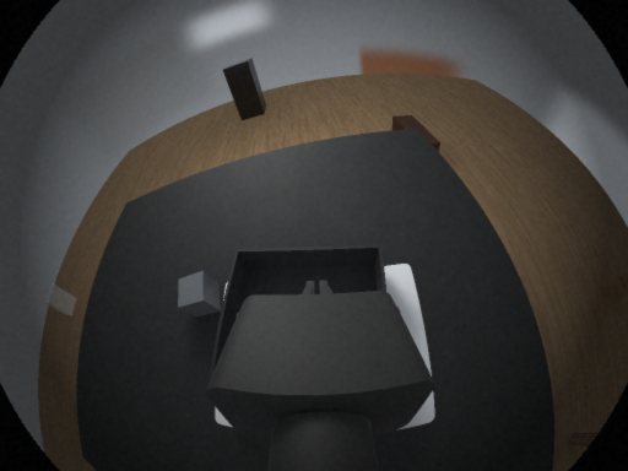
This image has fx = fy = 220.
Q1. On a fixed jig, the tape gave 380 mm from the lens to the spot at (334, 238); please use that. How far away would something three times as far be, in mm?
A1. It works out to 1140 mm.

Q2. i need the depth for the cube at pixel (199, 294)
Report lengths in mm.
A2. The depth is 294 mm.

